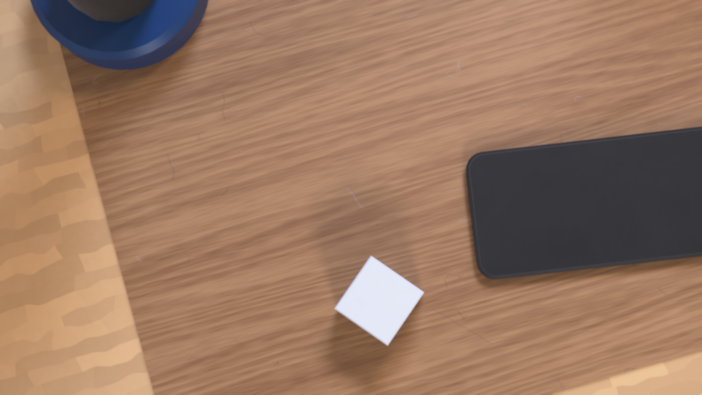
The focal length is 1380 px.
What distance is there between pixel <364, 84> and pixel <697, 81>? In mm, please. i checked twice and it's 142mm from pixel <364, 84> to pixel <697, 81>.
142mm
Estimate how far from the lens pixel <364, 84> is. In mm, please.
592mm
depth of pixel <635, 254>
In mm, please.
574mm
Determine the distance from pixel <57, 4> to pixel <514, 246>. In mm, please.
216mm
